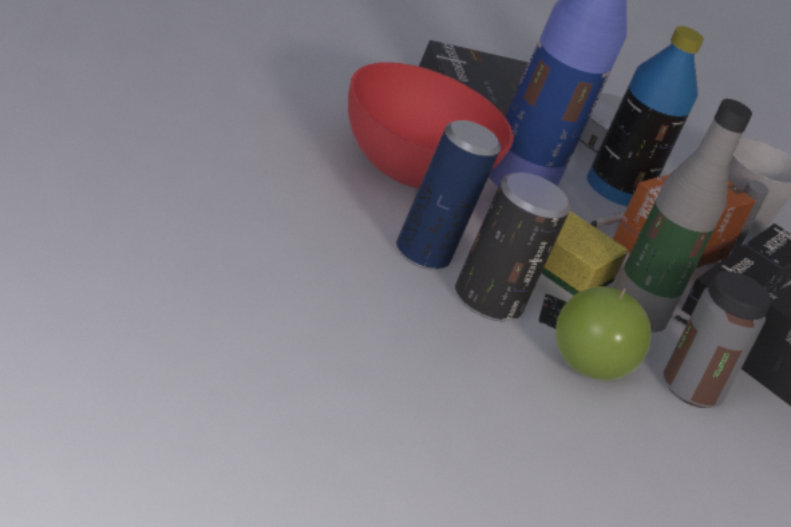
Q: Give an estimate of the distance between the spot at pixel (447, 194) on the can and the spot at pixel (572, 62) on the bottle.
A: 0.23 metres
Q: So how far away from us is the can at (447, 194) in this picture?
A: 2.3 metres
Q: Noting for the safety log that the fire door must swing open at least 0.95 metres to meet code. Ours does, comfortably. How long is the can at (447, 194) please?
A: 0.14 metres
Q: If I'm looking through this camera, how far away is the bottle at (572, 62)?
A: 2.46 metres
